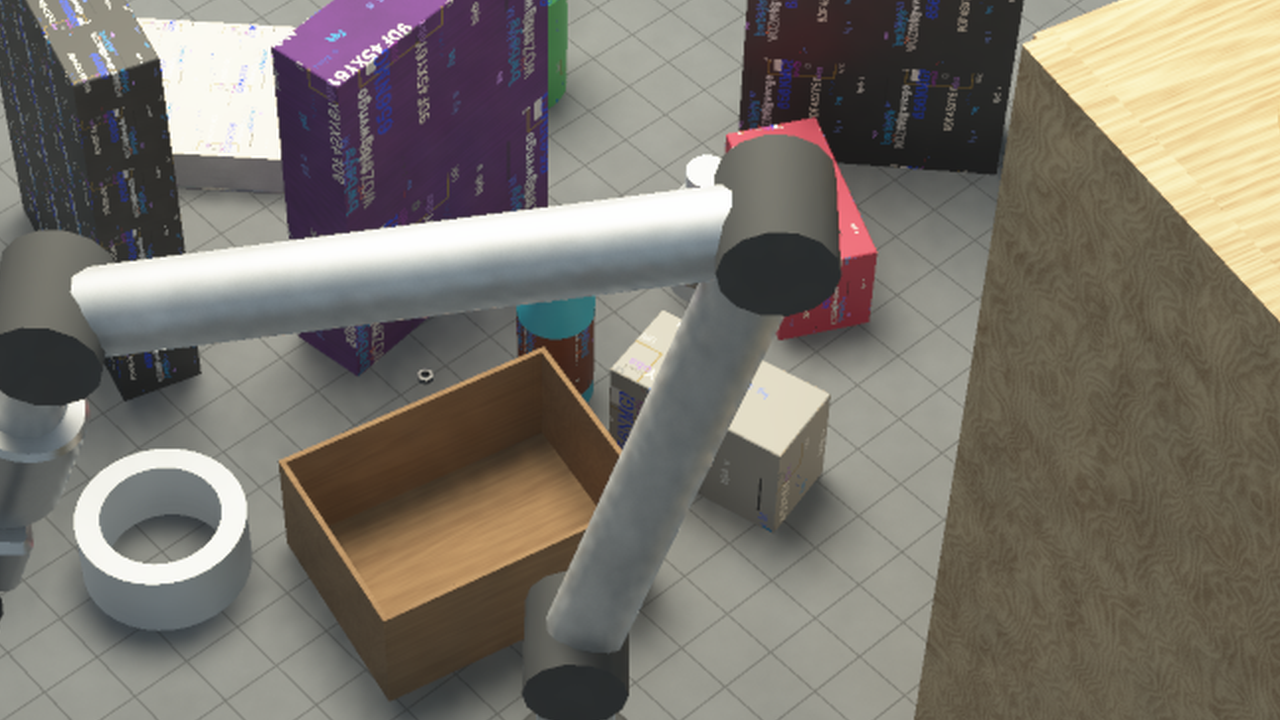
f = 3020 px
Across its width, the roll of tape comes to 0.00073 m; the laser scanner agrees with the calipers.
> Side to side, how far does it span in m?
Roughly 0.1 m. The 0.00073 m figure must have the wrong number or unit.
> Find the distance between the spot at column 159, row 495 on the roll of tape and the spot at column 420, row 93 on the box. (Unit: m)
0.31 m.
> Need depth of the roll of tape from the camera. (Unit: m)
1.92 m.
